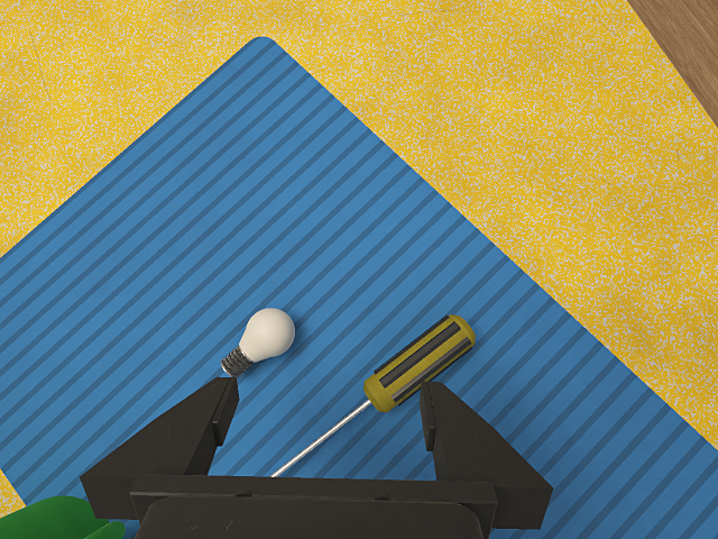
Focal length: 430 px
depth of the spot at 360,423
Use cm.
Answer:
The depth of the spot at 360,423 is 23.6 centimeters.
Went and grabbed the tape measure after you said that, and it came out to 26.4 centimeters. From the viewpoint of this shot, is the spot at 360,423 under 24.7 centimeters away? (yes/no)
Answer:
No
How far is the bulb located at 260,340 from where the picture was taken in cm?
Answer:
The distance from the camera to the bulb located at 260,340 is 24.8 centimeters.
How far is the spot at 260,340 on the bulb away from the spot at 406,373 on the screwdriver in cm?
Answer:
The direct distance between the spot at 260,340 on the bulb and the spot at 406,373 on the screwdriver works out to 8.7 centimeters.
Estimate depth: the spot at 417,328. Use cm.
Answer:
The camera is separated from the spot at 417,328 by 27.3 centimeters.
